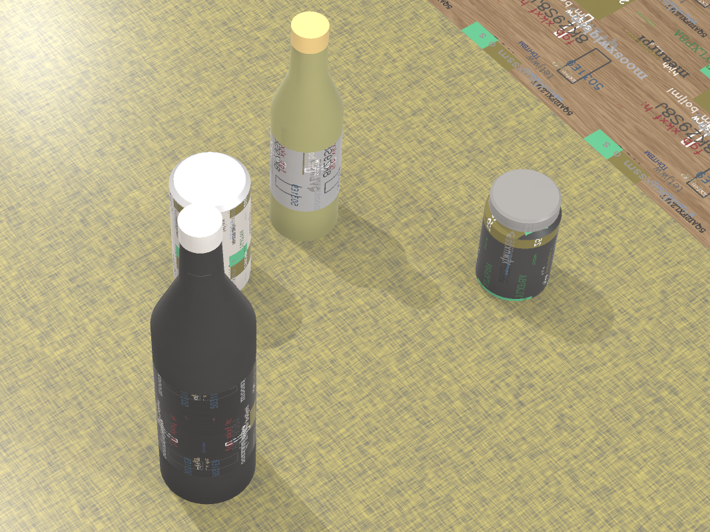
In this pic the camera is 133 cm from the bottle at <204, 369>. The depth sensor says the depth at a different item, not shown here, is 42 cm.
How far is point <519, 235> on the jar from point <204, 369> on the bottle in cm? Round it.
33
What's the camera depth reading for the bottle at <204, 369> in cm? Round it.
133
